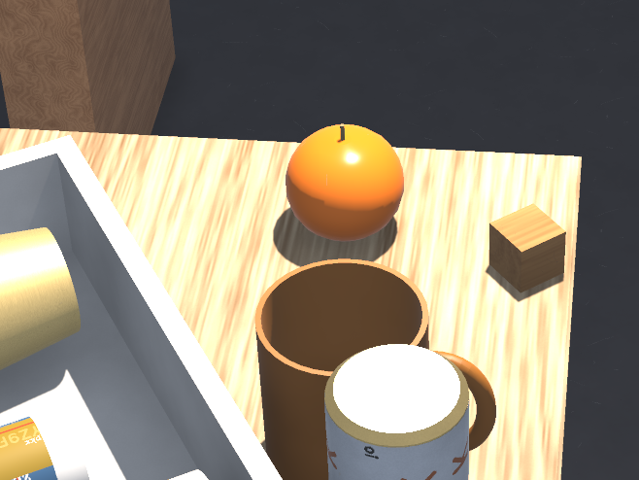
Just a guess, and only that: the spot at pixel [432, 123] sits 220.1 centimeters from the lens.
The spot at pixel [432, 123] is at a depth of 272 centimeters.
